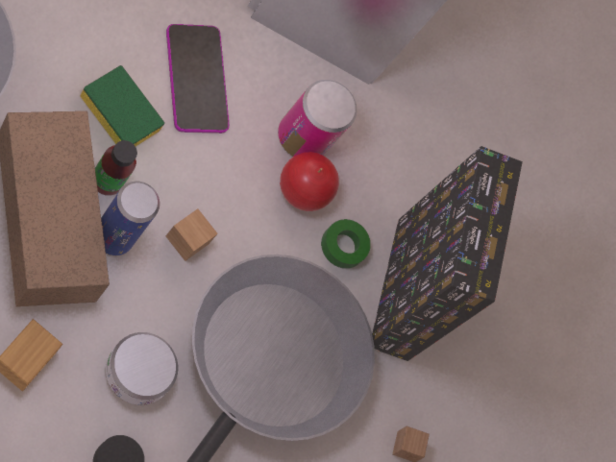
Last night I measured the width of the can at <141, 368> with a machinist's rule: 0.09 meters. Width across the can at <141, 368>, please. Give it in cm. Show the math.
True size = 9.0 cm (given)
Answer: 9.0 cm
